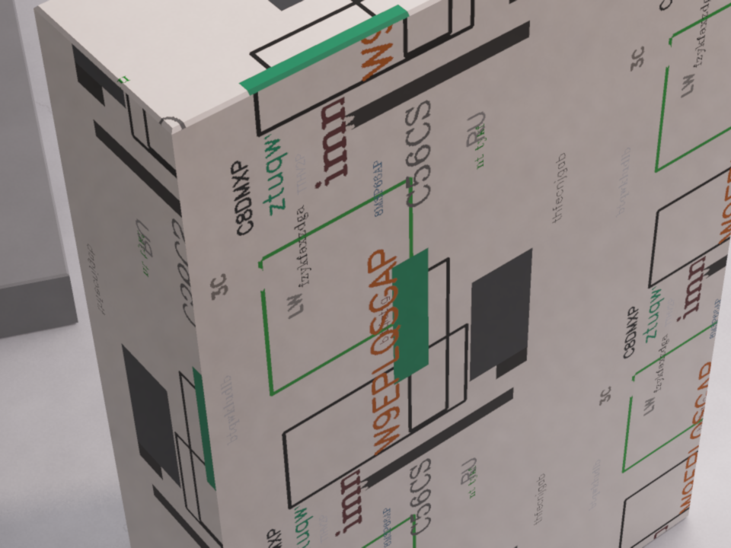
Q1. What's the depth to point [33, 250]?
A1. 68.8 cm

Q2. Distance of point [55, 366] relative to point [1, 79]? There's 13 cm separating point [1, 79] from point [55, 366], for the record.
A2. 13 cm

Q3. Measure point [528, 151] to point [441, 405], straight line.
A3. 7.3 cm

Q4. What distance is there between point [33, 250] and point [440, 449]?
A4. 22.6 cm

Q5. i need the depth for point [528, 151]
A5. 43.6 cm

